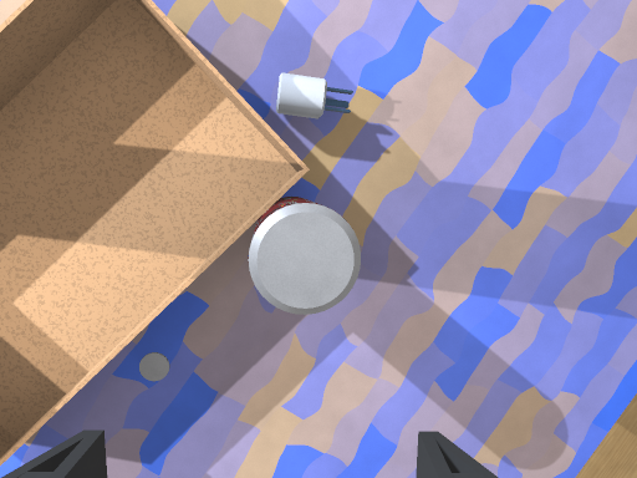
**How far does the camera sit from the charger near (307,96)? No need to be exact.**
31 centimeters

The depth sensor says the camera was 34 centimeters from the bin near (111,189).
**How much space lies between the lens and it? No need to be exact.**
34 centimeters

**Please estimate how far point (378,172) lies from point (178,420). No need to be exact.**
24 centimeters

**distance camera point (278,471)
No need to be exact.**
38 centimeters

